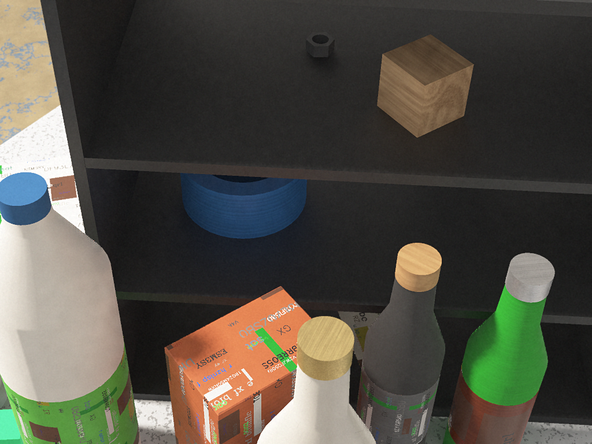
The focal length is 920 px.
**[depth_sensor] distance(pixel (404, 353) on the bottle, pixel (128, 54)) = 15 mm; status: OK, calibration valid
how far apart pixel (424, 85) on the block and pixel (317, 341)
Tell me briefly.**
Somewhere around 213 mm.

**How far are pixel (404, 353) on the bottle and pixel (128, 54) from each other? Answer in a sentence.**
15 mm can't be right. It looks like about 307 mm.

